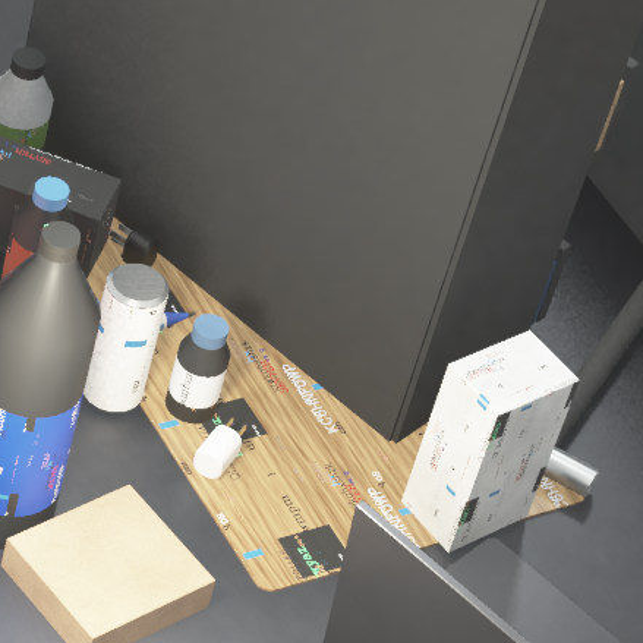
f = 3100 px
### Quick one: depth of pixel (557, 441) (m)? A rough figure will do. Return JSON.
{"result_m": 2.7}

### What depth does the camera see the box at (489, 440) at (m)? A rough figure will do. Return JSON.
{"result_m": 2.5}

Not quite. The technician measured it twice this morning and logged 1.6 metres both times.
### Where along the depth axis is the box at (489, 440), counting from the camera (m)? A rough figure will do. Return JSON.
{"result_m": 1.6}

